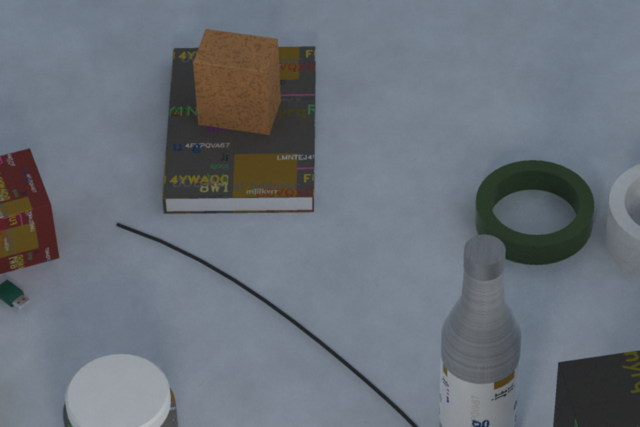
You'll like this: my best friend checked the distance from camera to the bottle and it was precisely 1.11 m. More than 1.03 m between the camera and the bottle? yes
